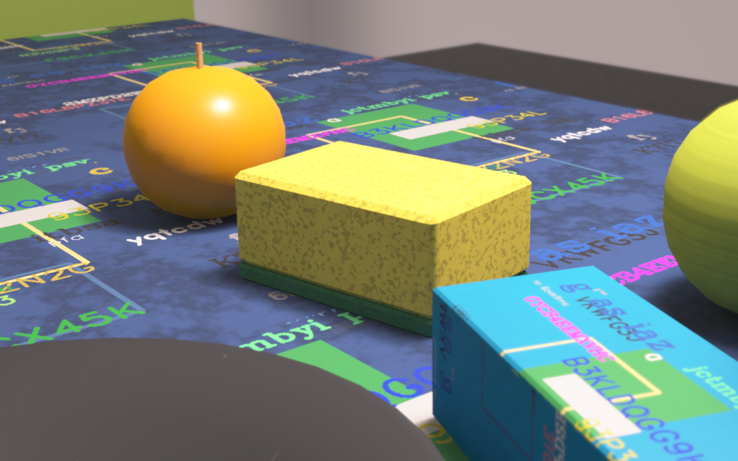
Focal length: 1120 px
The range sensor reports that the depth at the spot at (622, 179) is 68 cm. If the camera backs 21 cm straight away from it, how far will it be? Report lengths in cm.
89 cm
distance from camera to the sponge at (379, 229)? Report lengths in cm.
Approximately 46.4 cm
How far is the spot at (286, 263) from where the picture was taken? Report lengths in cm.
Approximately 50.7 cm
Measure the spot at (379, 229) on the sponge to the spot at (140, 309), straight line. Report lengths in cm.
Approximately 11.7 cm
